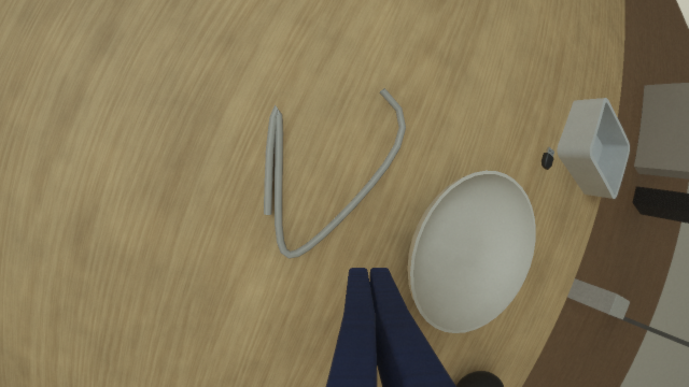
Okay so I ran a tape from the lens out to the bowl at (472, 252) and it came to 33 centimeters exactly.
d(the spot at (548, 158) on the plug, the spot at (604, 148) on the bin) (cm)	17
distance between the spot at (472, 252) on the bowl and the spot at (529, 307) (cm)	16
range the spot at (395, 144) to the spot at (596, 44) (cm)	43
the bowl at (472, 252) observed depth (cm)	33
